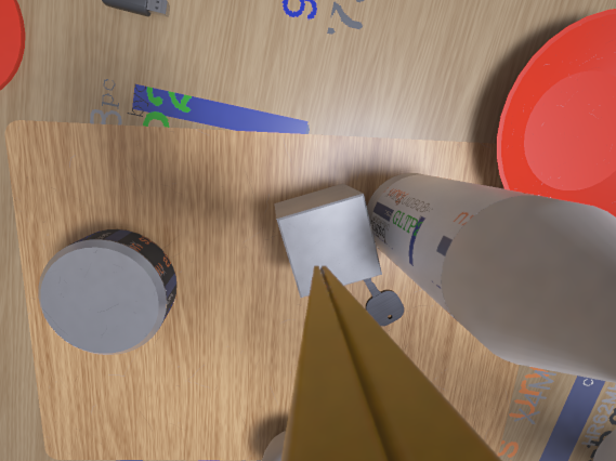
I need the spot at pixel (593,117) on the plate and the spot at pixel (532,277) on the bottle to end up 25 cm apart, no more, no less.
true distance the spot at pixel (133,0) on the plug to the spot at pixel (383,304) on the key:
28 cm
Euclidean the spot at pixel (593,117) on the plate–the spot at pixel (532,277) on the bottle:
21 cm
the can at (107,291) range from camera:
20 cm
